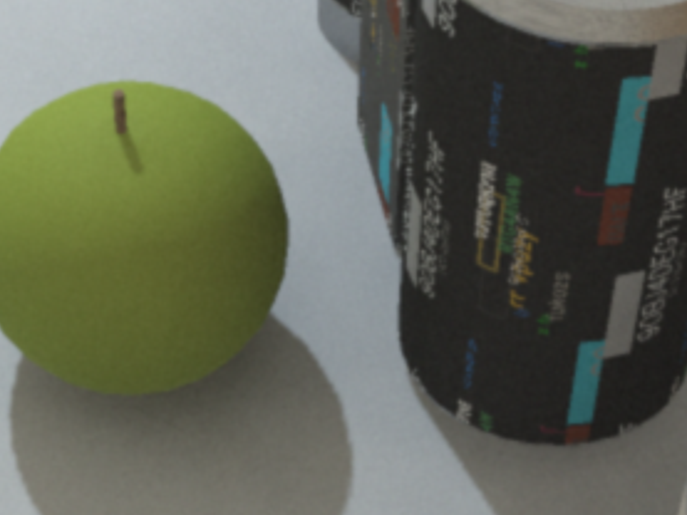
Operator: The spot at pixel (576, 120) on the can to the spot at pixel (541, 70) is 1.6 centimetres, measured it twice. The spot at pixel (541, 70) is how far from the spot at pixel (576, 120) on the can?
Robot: 1.6 centimetres
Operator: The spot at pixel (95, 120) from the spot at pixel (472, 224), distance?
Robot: 10.6 centimetres
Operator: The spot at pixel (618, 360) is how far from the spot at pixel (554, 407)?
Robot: 2.3 centimetres
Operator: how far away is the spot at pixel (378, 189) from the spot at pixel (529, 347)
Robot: 11.7 centimetres
